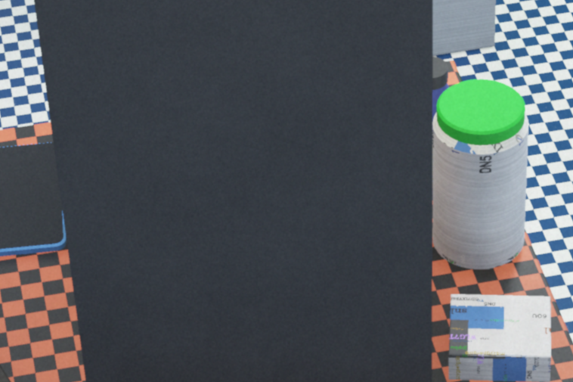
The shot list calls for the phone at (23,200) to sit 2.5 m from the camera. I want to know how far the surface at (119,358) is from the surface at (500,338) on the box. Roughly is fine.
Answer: ~0.3 m.
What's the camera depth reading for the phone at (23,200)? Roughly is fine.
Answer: ~2.1 m.
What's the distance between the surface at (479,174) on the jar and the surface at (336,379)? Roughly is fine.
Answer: ~0.2 m.
